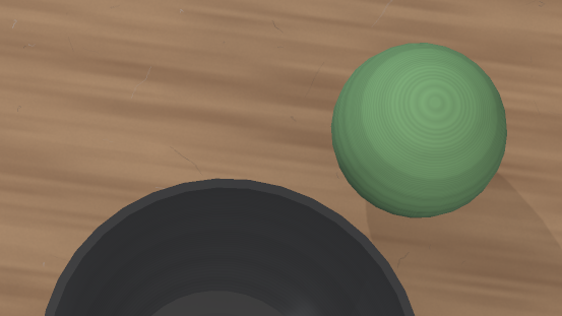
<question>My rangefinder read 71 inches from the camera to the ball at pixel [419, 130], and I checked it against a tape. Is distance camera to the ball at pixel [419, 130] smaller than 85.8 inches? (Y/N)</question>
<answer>Y</answer>
